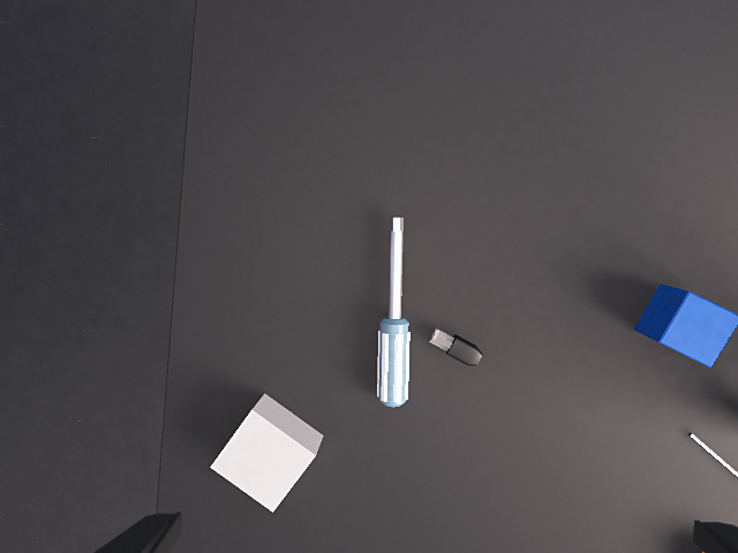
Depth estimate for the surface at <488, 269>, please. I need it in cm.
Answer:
37.1
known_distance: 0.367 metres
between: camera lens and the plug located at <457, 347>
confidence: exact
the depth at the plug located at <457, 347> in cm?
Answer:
36.7
